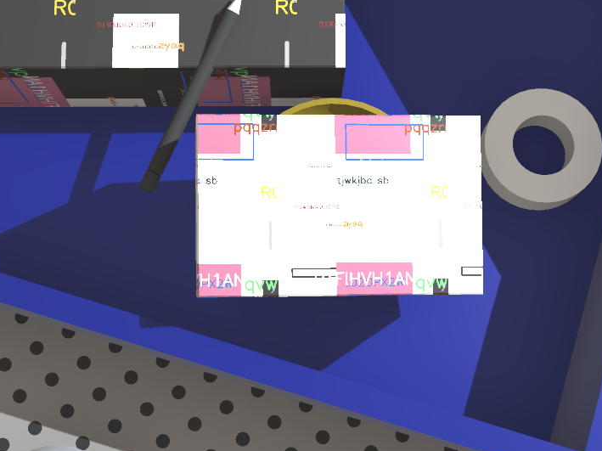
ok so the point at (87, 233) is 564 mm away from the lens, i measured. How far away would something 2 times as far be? 1128 mm.
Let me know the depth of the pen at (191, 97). 516 mm.
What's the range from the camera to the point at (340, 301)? 558 mm.
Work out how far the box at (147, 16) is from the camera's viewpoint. 521 mm.
